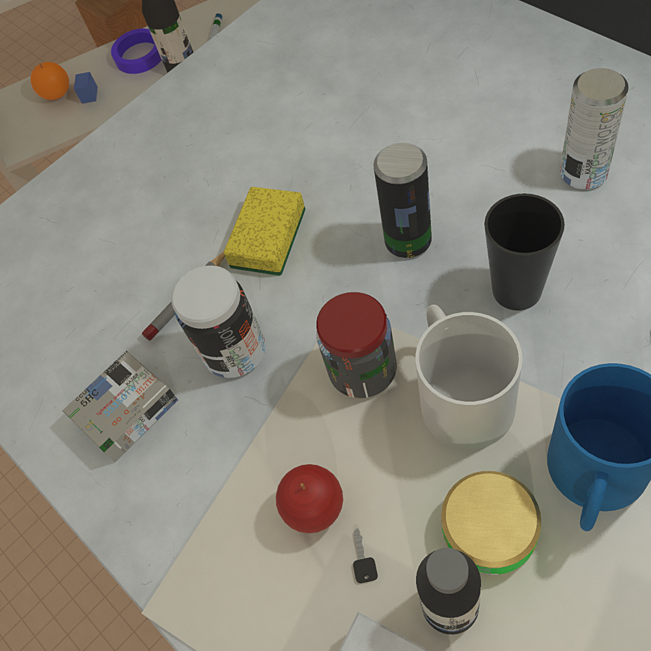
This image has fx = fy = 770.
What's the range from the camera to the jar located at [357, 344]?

70 centimeters

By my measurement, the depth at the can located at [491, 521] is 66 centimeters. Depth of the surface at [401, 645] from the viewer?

61 centimeters

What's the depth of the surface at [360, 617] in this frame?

62 centimeters

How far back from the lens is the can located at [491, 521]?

66 centimeters

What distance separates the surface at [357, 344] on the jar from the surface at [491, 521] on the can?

19 centimeters

